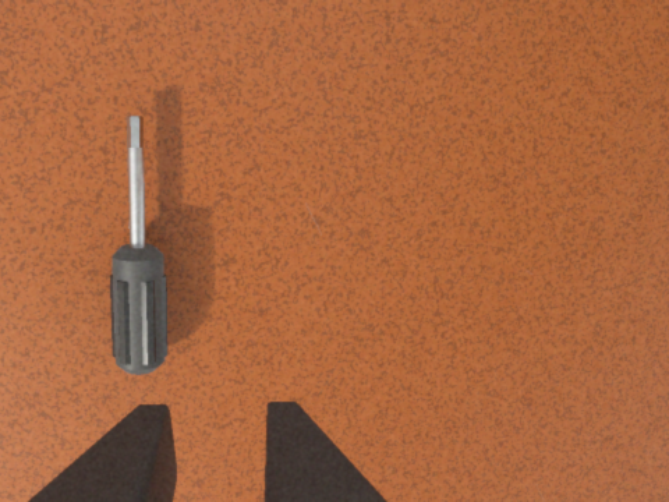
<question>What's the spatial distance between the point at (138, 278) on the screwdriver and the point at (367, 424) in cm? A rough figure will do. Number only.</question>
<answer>11</answer>
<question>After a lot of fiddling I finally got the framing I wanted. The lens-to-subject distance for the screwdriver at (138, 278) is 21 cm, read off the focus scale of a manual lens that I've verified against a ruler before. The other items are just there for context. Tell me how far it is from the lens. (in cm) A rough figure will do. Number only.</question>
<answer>21</answer>
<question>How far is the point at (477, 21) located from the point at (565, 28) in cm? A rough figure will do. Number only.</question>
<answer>4</answer>
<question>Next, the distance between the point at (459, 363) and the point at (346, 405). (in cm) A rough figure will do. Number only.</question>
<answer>5</answer>
